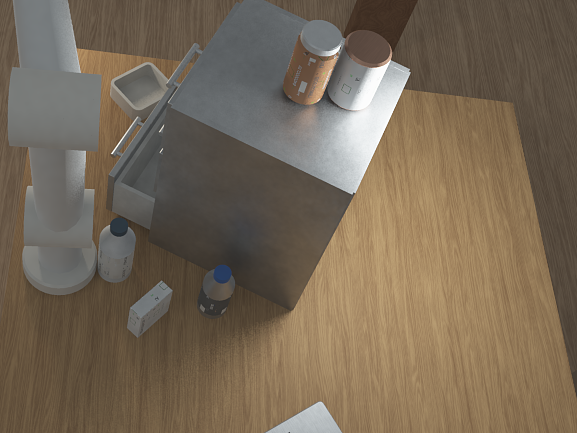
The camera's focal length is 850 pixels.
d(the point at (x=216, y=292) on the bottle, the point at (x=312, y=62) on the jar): 45.4 centimetres
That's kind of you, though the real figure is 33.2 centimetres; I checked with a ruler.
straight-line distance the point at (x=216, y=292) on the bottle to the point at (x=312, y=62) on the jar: 33.2 centimetres
